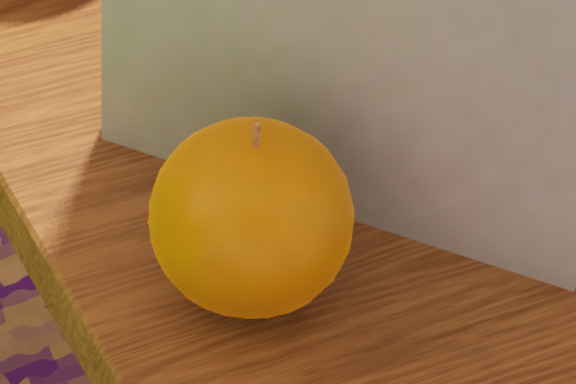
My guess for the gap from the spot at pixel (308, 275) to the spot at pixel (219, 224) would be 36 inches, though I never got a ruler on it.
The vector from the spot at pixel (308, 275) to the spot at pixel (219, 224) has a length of 1.6 inches.
